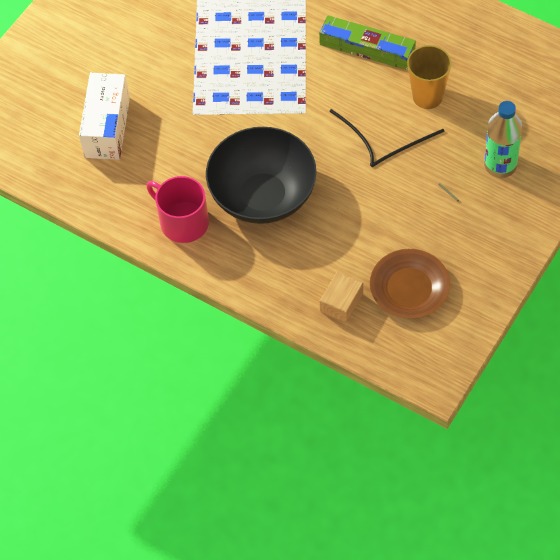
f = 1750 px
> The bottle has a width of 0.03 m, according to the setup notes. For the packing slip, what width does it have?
0.03 m
